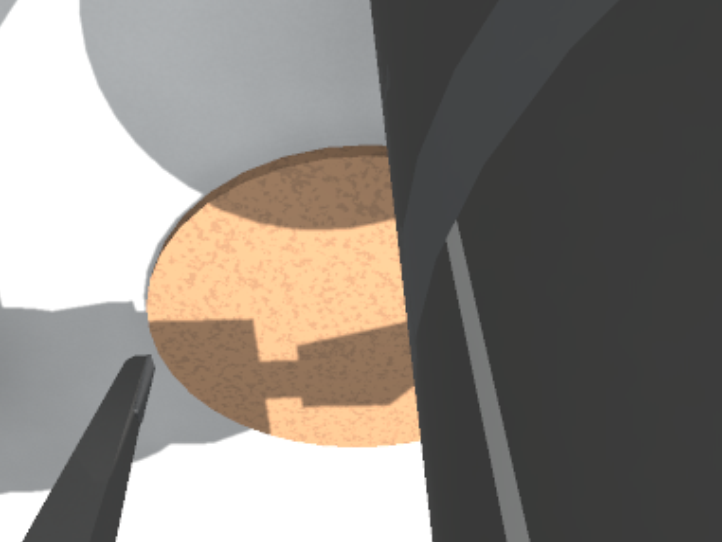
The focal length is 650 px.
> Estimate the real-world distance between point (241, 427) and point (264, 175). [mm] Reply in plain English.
It's about 96 millimetres.
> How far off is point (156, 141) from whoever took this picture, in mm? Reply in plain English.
Maybe 125 millimetres.
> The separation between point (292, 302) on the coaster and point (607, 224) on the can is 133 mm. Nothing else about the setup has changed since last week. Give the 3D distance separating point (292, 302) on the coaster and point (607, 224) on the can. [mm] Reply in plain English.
133 millimetres, going by the figure you gave.
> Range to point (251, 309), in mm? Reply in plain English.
It's 154 millimetres away.
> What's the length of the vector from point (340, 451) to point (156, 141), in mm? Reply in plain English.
Straight line: 120 millimetres.
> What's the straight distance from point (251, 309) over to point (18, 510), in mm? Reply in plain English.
I get 140 millimetres.
